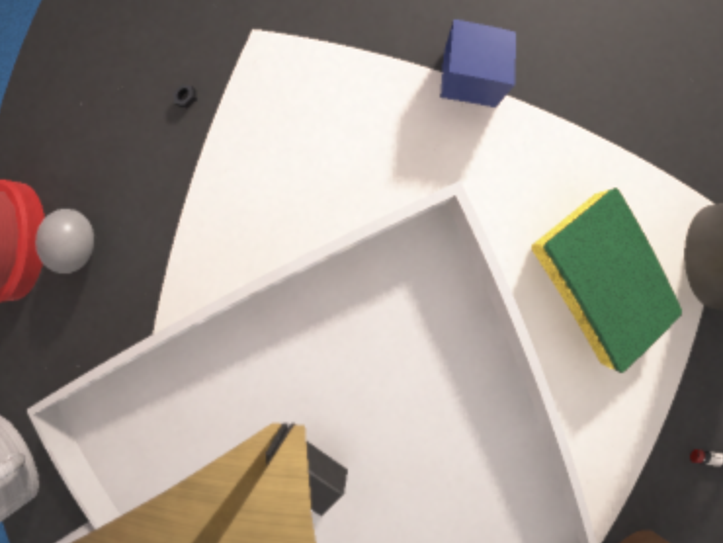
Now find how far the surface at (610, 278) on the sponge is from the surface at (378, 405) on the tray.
about 143 millimeters

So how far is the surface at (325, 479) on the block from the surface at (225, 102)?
about 217 millimeters

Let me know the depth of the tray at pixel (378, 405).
about 210 millimeters

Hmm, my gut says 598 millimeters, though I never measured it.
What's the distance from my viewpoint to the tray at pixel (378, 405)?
about 210 millimeters

